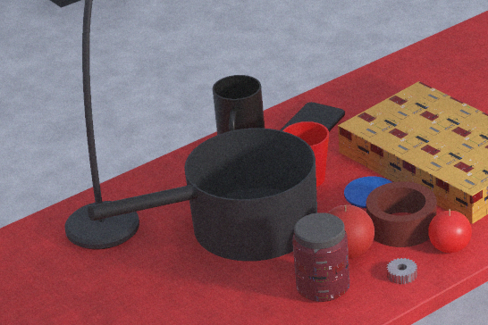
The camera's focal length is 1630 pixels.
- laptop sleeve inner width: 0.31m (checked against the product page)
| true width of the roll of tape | 0.11m. |
